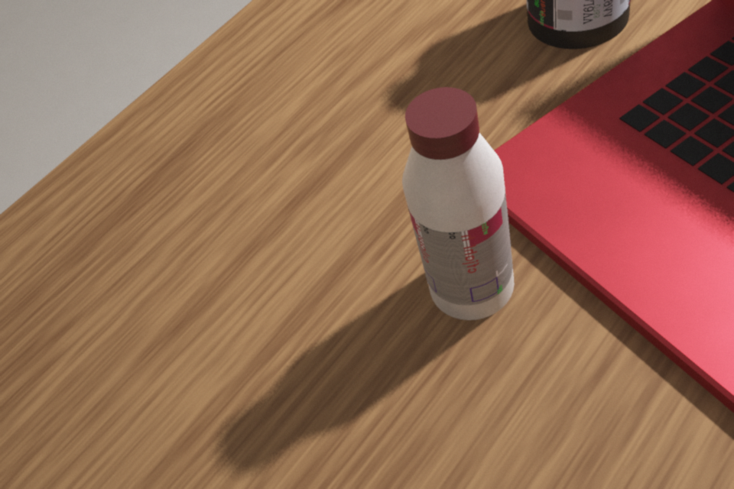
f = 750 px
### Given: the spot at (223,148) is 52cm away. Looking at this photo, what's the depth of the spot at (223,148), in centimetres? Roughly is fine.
52cm

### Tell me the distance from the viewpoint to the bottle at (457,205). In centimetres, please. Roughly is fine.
approximately 33cm

